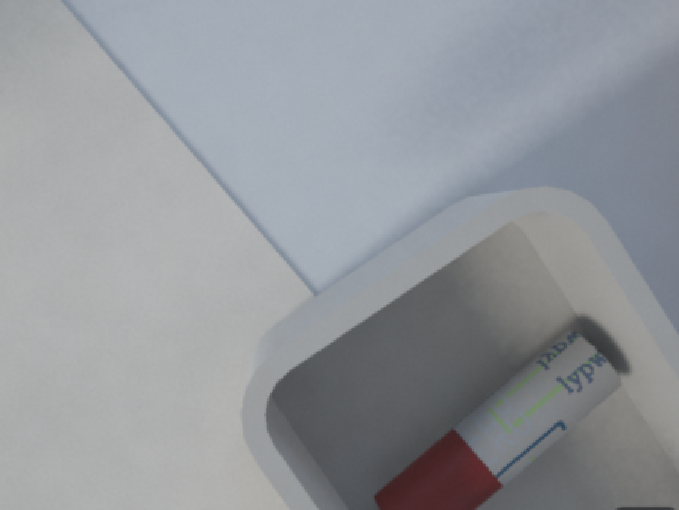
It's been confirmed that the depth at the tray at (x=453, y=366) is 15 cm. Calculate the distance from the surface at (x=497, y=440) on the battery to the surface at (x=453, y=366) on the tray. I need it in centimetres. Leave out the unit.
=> 1.9
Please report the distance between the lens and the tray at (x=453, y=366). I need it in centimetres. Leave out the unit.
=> 15
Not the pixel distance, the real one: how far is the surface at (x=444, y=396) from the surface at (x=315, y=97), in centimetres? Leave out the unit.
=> 6.7
